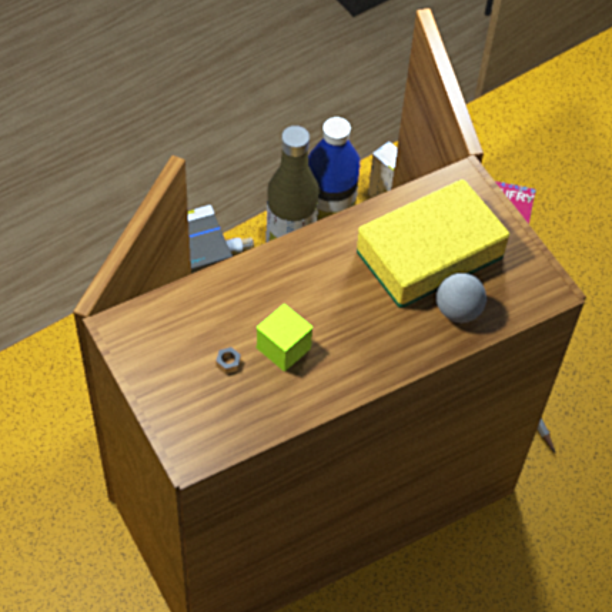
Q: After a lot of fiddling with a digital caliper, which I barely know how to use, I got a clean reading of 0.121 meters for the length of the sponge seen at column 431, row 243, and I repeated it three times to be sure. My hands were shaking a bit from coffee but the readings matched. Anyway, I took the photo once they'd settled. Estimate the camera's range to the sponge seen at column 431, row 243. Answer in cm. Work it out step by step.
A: True size = 12.1 cm (from the question)
Opposite edges: (373, 272), (491, 212)
Size in the image = sqrt((491 - 373)^2 + (272 - 212)^2) = 132 px
Focal length ≈ 1370 px
Distance from the camera = focal length * true size / size in the image = 1370 * 12.1 / 132 = 125.6 cm
